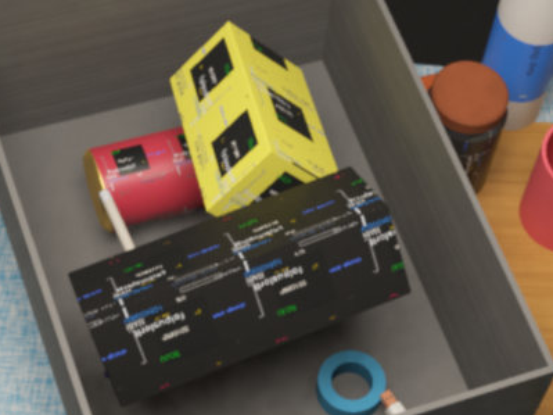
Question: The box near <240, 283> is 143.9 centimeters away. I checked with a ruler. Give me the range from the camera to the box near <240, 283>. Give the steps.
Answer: Distance from the camera = 143.9 cm (from the question)
Answer: 143.9 cm
